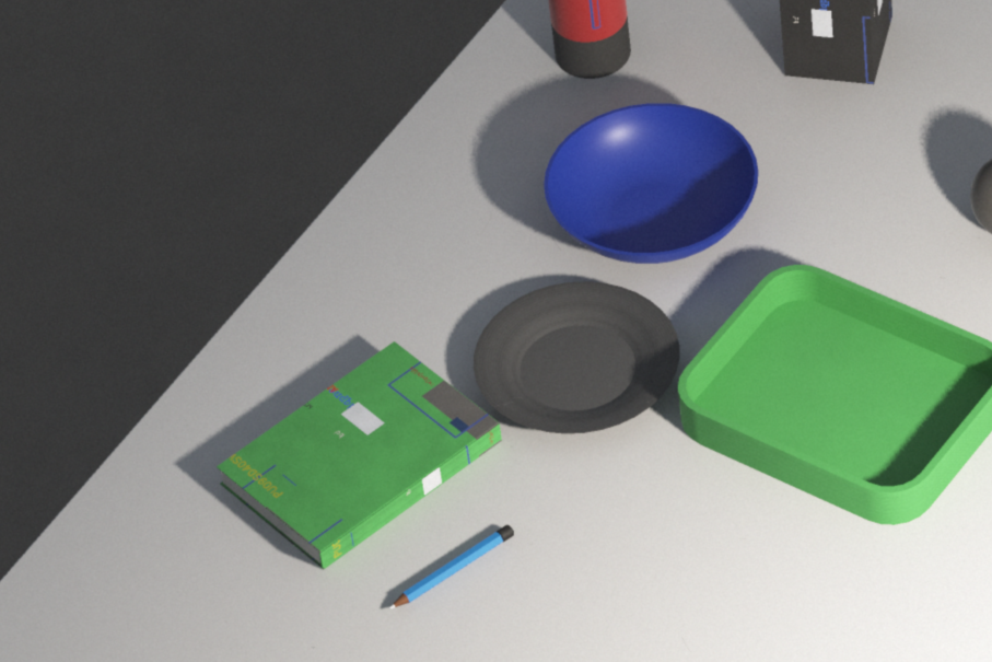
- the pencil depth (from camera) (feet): 12
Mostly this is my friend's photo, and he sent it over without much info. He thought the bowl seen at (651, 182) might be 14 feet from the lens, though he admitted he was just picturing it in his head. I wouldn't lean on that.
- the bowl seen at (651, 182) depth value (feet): 13
